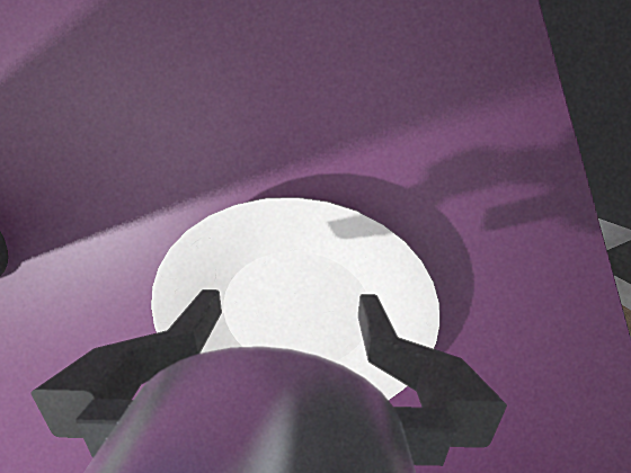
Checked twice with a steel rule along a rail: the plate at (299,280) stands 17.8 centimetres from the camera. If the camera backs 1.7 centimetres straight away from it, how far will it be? That comes to 19.5 centimetres.
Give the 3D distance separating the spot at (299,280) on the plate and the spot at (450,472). I get 29.4 centimetres.
